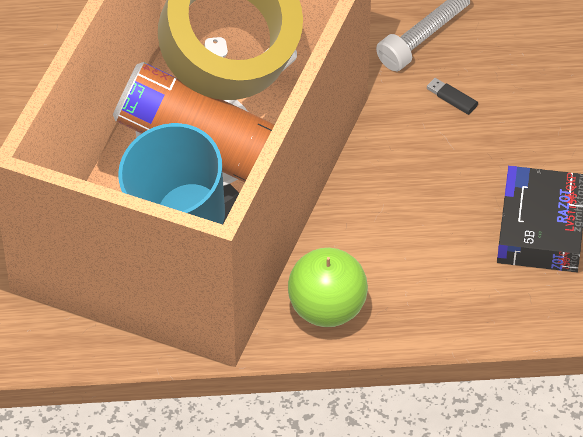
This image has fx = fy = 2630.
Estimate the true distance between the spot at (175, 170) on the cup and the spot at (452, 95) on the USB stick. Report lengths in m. ~0.29 m
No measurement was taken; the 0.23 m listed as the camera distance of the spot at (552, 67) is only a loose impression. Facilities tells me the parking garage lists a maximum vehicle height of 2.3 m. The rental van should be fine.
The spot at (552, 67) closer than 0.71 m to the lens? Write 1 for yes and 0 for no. 0
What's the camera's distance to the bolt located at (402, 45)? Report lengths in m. ~2.28 m
